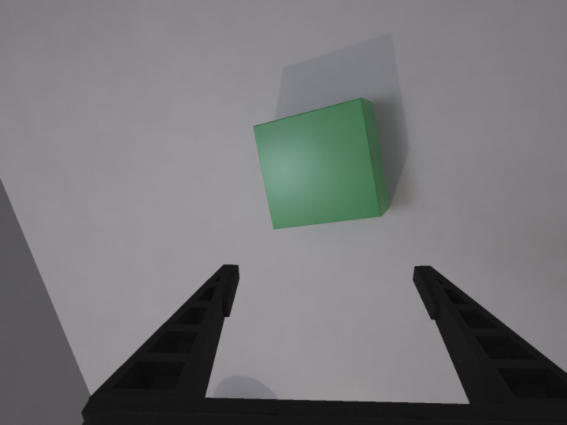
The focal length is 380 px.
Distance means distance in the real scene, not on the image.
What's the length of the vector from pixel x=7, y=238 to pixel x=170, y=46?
I get 62.2 cm.
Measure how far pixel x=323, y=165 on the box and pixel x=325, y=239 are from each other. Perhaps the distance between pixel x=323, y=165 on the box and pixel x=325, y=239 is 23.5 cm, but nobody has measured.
They're about 7.4 cm apart.
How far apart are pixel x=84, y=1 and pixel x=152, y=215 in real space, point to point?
Around 22.1 cm.
